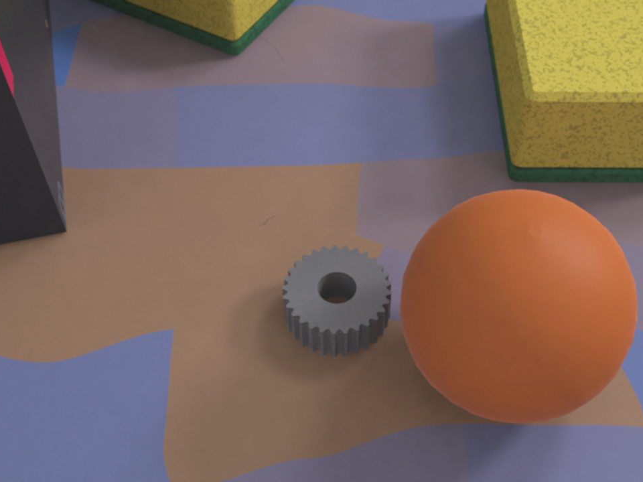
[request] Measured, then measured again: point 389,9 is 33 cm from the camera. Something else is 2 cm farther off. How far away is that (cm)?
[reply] 35 cm
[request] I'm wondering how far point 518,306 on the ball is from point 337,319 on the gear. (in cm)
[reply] 6 cm
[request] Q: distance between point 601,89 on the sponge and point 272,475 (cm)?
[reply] 14 cm
